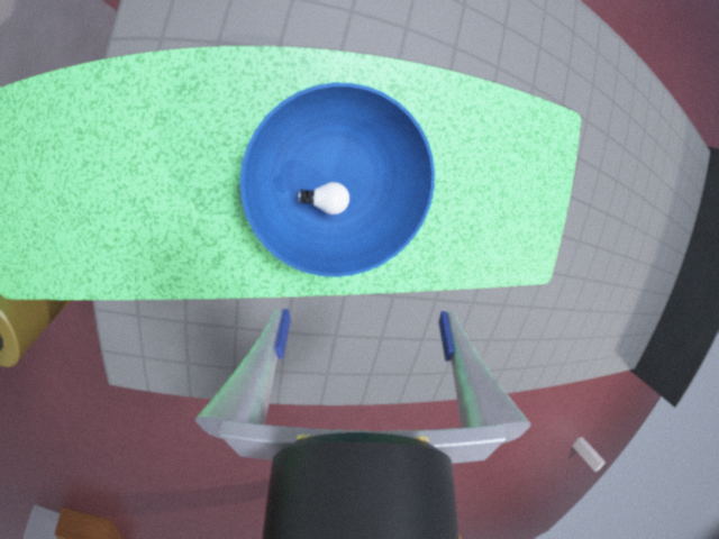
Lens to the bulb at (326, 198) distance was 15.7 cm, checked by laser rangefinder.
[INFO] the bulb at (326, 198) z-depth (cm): 15.7
